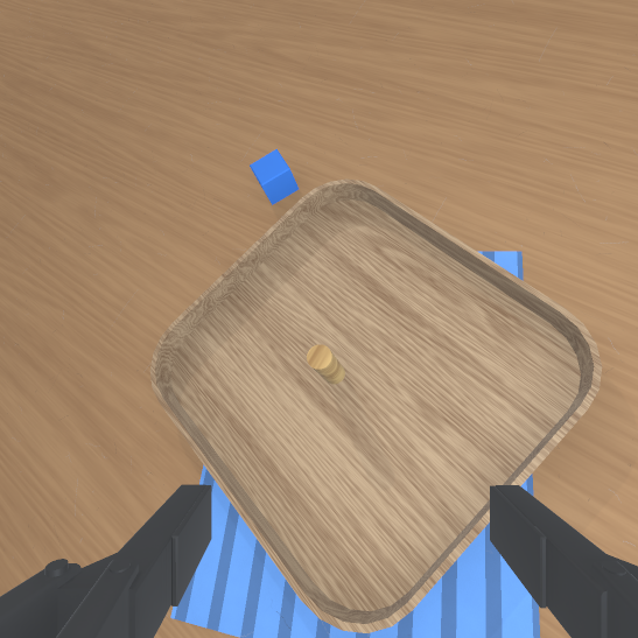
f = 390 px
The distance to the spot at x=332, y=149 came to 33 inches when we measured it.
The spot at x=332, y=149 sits 33 inches from the camera.
